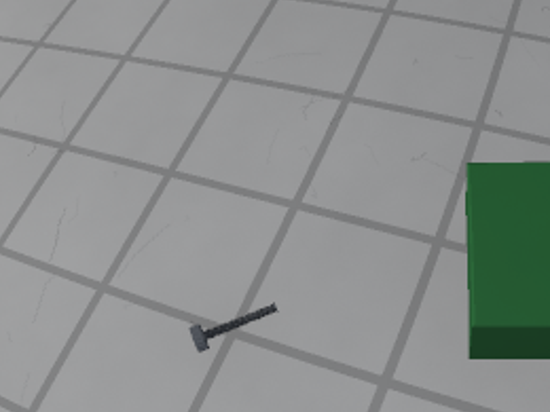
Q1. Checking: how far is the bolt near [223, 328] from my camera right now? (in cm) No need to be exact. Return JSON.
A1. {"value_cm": 27}

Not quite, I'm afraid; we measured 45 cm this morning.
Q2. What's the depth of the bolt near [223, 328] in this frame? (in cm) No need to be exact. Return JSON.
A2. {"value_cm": 45}

